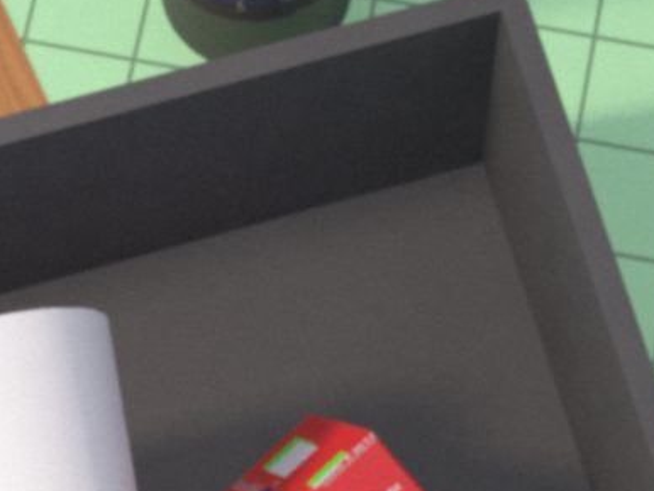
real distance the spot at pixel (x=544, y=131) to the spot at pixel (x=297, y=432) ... 125 millimeters.
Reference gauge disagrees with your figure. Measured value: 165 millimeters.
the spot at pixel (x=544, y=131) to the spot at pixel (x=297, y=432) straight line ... 165 millimeters.
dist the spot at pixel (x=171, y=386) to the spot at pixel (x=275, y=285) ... 58 millimeters.
